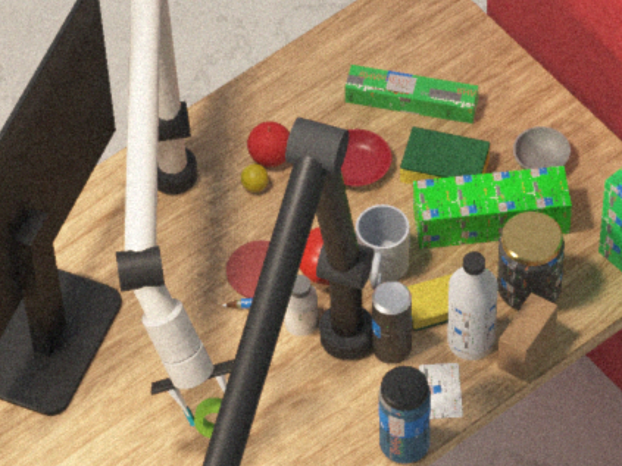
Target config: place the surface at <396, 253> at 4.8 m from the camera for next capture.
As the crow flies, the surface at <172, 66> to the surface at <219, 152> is 0.23 m.
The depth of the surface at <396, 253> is 4.28 m.
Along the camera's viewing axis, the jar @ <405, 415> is 4.06 m out.
